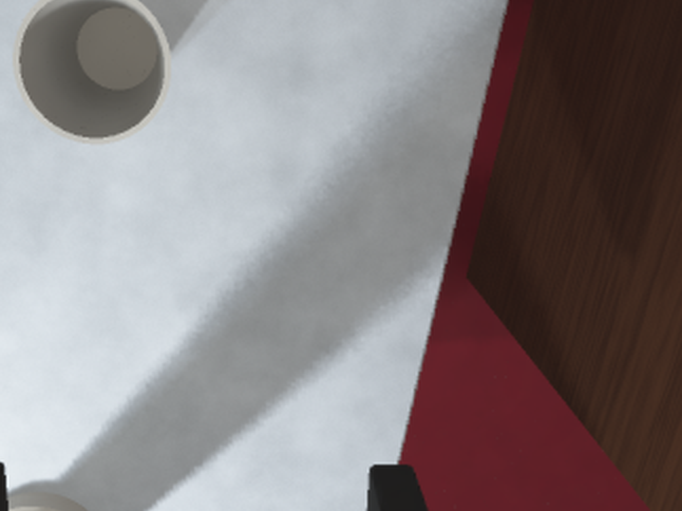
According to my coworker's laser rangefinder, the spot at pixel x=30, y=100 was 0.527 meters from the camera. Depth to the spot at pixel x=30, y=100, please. 0.527 meters
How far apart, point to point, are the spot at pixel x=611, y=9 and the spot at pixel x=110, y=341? 1.044 meters
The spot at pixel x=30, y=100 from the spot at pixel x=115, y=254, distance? 0.194 meters
